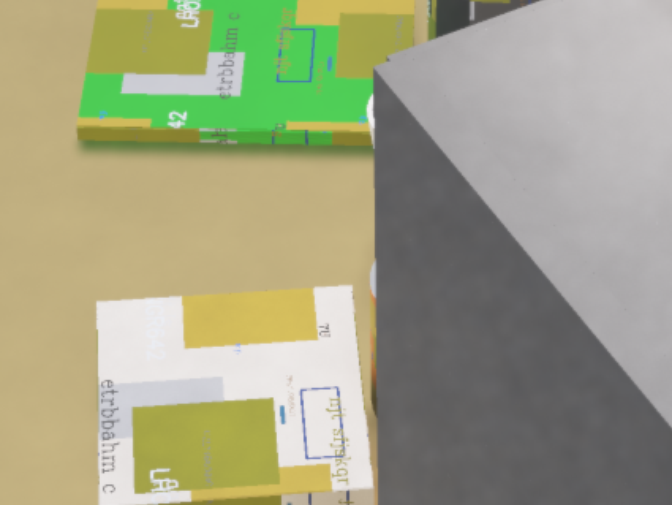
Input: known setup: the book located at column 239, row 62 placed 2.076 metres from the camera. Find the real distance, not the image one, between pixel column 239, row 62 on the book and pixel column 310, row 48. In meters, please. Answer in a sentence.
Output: A string stretched from pixel column 239, row 62 on the book to pixel column 310, row 48 would measure 0.056 metres.
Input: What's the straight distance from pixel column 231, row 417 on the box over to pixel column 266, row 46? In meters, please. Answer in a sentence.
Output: Taking depth into account, pixel column 231, row 417 on the box and pixel column 266, row 46 are 0.405 metres apart.
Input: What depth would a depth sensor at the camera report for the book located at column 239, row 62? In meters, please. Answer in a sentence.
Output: The book located at column 239, row 62 is at a depth of 2.076 metres.
